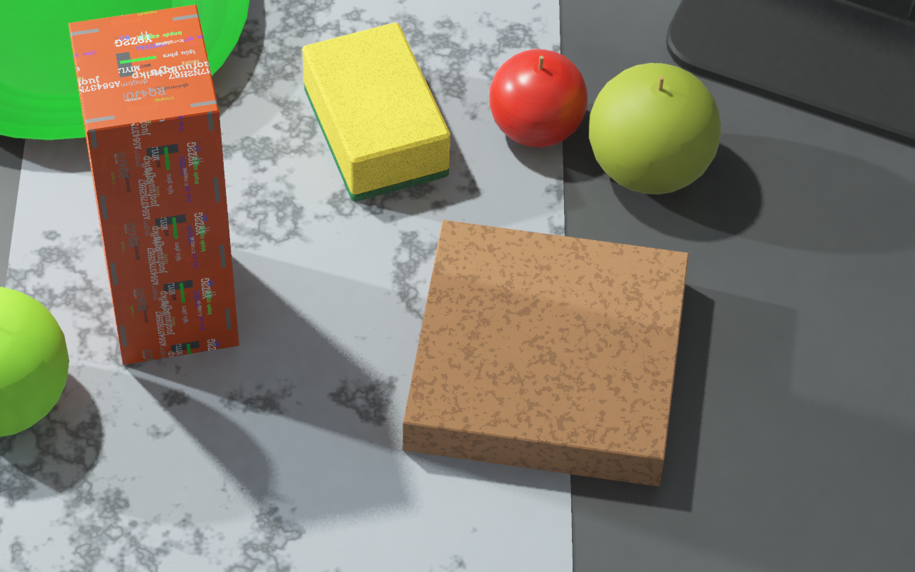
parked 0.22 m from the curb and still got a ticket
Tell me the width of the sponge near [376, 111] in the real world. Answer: 0.07 m.
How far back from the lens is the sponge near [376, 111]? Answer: 1.49 m.
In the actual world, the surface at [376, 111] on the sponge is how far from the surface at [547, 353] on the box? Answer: 0.19 m.
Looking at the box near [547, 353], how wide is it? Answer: 0.14 m.
